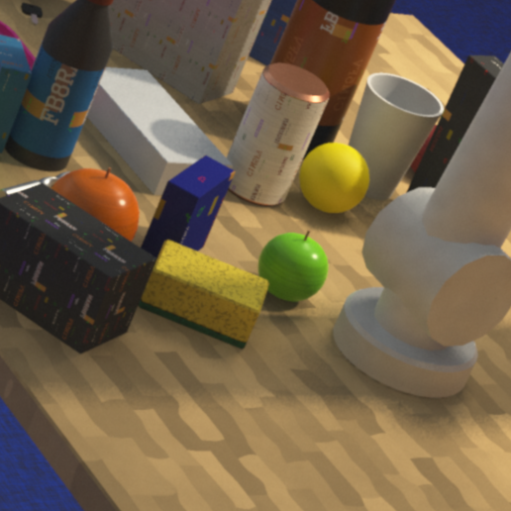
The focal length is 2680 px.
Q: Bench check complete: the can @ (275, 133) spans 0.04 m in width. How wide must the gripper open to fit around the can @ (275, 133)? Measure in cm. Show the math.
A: Physical size ≈ 4.0 cm (as stated)
There's nothing to calculate: the width is 4.0 cm.
